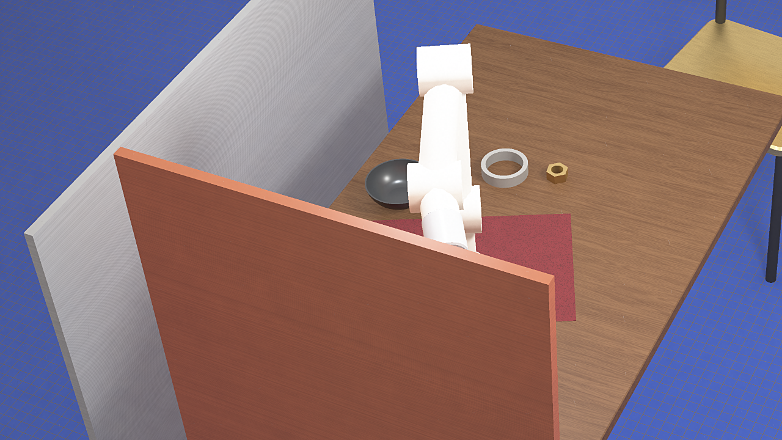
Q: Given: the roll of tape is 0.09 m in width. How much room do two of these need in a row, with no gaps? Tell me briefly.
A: That comes to 0.18 m.
